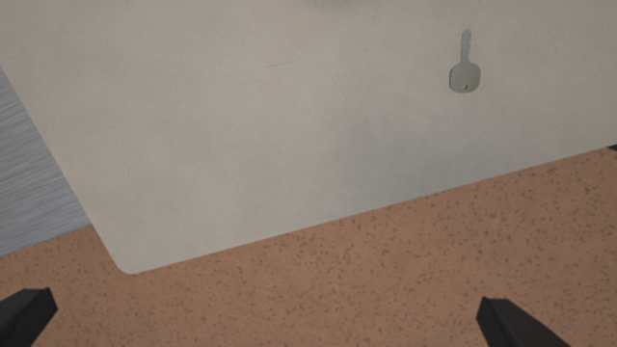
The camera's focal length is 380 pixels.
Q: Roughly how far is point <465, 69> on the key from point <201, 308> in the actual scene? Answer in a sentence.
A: I get 122.5 centimetres.
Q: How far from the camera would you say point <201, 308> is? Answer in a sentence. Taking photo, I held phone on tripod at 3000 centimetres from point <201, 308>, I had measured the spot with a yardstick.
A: About 129 centimetres, going by the photo. Is 3000 centimetres a typo?
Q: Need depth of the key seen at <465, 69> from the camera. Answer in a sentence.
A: It's about 30.1 centimetres away.
